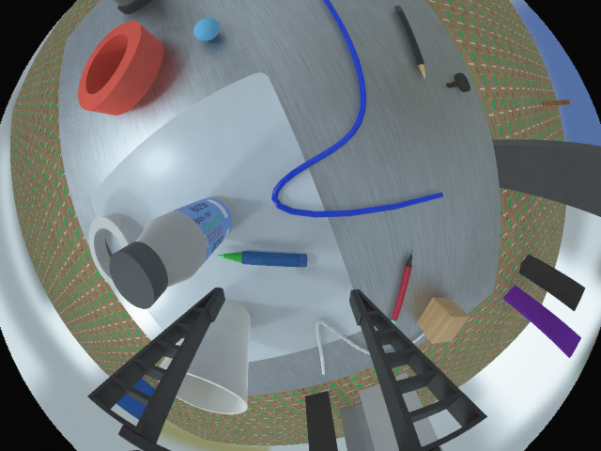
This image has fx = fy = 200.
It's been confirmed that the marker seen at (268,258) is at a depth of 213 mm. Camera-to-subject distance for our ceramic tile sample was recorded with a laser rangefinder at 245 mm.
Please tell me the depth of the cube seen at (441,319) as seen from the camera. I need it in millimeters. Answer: approximately 226 mm
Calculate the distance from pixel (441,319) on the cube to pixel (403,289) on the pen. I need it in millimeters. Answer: approximately 93 mm
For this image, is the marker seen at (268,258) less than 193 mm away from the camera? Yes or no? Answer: no
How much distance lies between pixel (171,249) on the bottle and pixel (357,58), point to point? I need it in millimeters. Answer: approximately 254 mm
